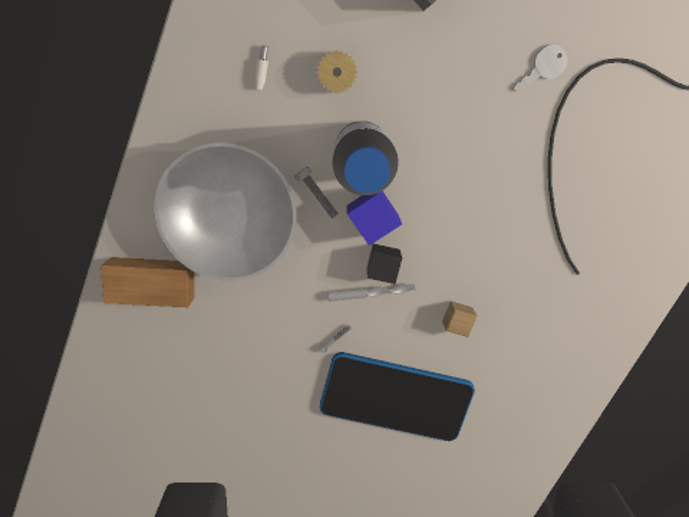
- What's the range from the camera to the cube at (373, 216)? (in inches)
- Roughly 18.1 inches.
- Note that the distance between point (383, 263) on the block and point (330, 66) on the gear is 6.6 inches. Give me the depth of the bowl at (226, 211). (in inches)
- Roughly 19.3 inches.
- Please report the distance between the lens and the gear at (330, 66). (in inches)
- Roughly 17.2 inches.
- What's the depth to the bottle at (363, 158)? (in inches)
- Roughly 14.4 inches.
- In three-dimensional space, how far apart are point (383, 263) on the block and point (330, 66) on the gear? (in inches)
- 6.6 inches.
